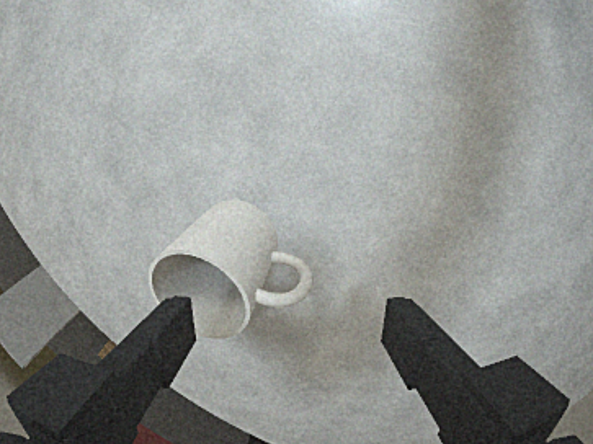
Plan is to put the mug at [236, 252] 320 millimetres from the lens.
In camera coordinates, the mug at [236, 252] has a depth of 177 millimetres.
